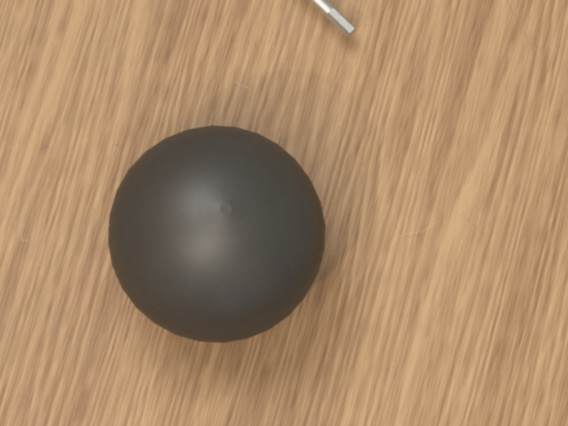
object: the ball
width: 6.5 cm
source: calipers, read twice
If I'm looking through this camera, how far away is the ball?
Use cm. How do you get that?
True span ≈ 6.5 cm (as stated)
Opposite edges: (113, 204), (320, 263)
Apparent span = √((320 - 113)² + (263 - 204)²) = 215 px
Focal length ≈ 2540 px
Distance = focal length · true span / apparent span = 2540 · 6.5 / 215 = 76.8 cm
